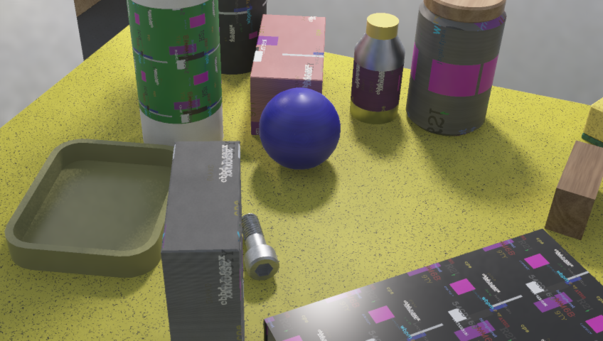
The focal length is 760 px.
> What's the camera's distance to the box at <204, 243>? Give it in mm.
368 millimetres.
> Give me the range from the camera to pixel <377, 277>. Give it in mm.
581 millimetres.
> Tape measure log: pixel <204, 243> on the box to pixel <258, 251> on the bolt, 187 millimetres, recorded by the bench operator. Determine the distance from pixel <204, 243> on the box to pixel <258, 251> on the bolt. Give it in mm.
187 millimetres.
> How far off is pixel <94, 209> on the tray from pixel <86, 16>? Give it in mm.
1764 millimetres.
